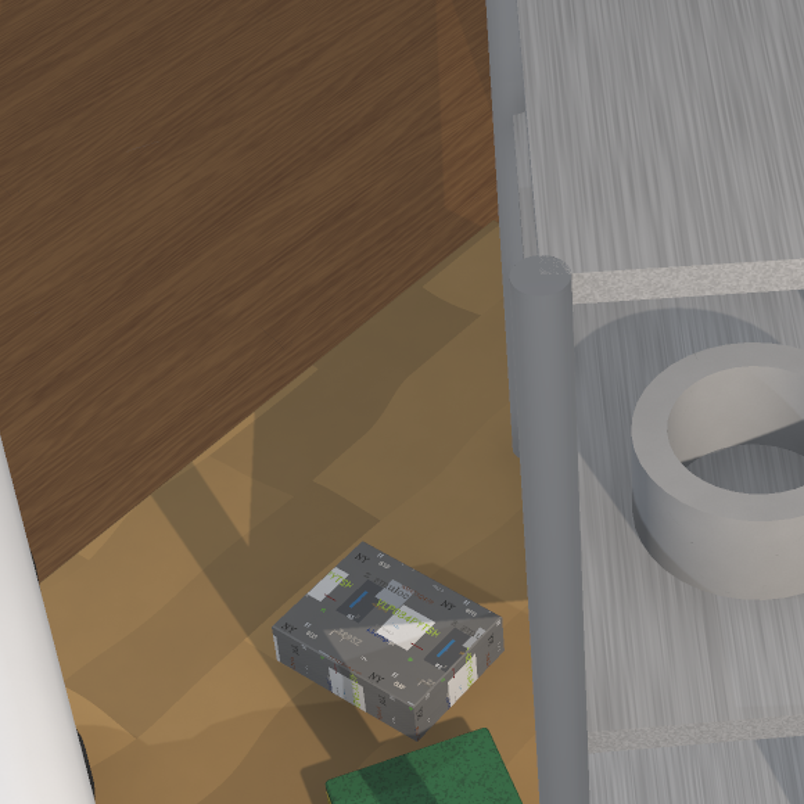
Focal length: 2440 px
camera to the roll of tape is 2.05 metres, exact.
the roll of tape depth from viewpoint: 2.05 metres.
